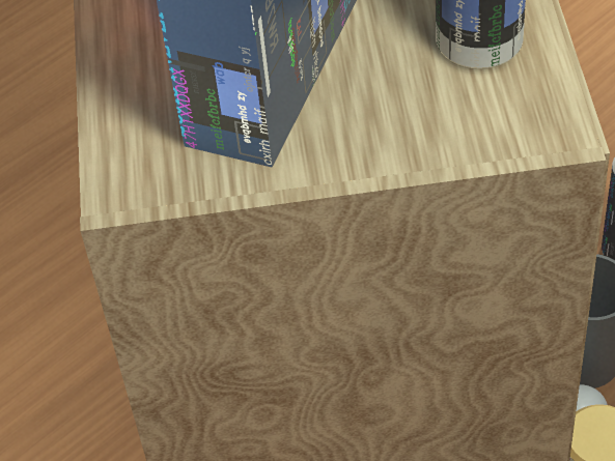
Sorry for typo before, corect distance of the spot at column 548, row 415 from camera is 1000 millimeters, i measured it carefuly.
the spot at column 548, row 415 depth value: 1000 millimeters
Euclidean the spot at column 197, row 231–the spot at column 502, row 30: 200 millimeters
